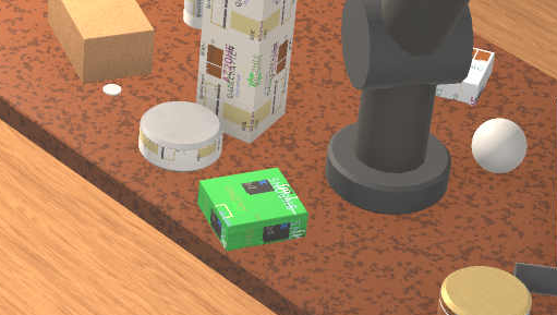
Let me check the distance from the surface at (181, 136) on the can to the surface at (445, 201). 0.27 metres
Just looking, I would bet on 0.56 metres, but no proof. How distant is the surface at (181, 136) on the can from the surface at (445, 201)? 0.27 metres
